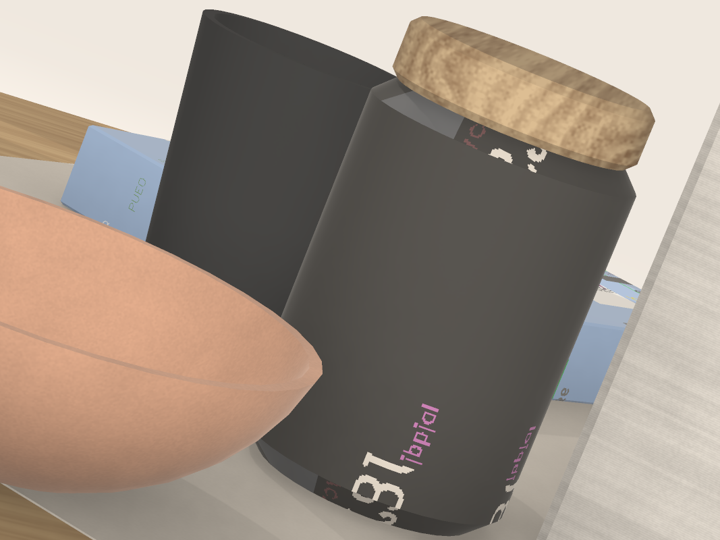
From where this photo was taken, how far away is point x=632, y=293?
about 91 cm
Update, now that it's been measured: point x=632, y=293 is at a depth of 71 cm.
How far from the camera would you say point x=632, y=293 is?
71 cm
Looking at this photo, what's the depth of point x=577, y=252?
about 48 cm
